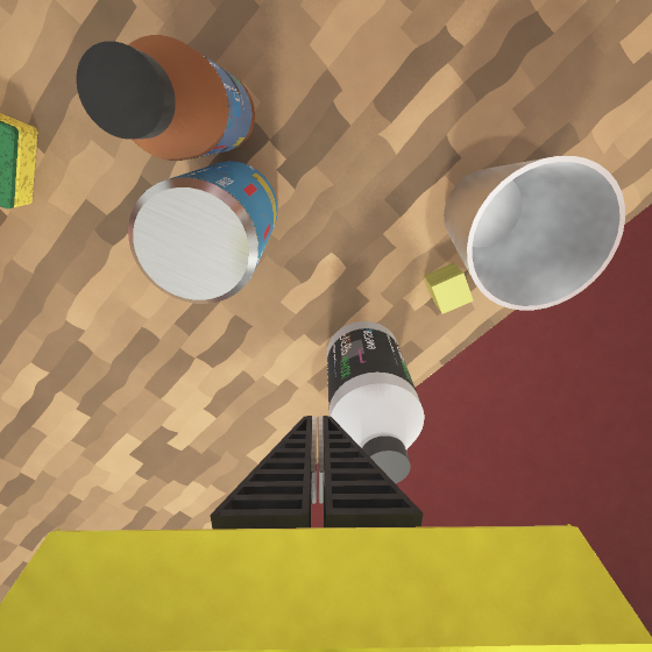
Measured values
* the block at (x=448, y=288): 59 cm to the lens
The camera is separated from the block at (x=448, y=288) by 59 cm.
